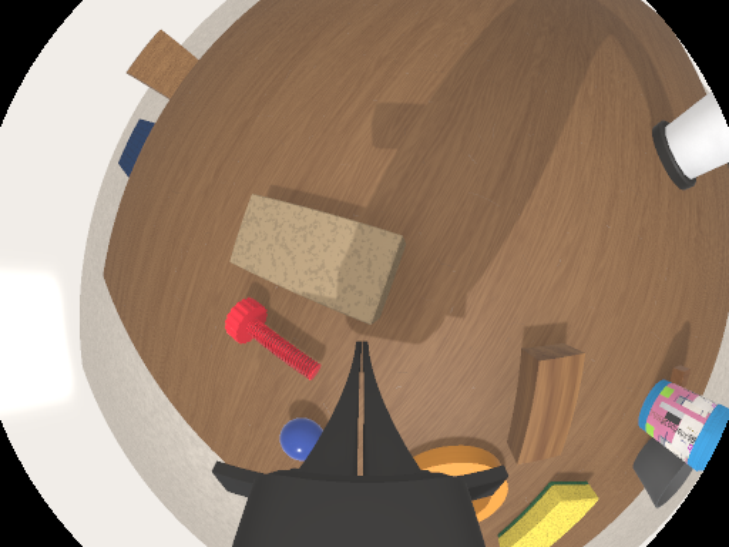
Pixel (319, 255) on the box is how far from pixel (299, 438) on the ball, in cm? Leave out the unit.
14
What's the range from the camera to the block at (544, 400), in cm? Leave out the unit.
12
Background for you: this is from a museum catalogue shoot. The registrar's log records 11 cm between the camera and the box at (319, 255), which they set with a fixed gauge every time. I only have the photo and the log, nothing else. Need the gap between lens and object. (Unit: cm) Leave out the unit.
11
